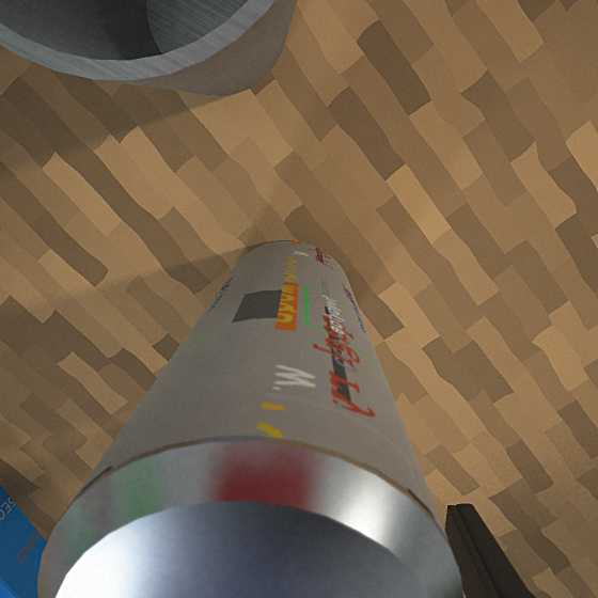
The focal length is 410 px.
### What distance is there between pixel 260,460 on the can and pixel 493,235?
6.1 inches.

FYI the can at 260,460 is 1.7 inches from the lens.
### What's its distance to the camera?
1.7 inches.

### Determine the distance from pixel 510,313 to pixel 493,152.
2.7 inches.

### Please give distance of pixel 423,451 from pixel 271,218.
5.2 inches.

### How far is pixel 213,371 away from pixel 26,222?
6 inches.

